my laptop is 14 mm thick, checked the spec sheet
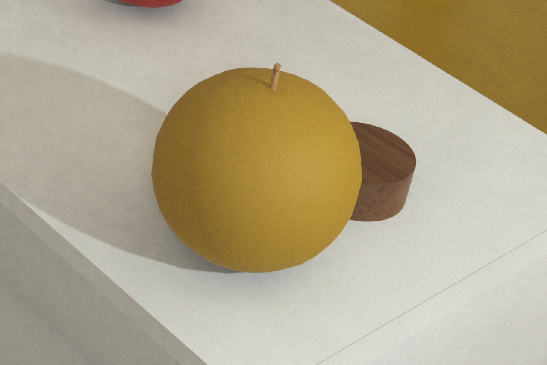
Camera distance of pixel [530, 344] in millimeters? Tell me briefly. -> In camera coordinates, pixel [530, 344] has a depth of 605 mm.
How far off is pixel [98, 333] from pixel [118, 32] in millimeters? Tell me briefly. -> A straight line from pixel [118, 32] to pixel [98, 333] would be 154 mm long.
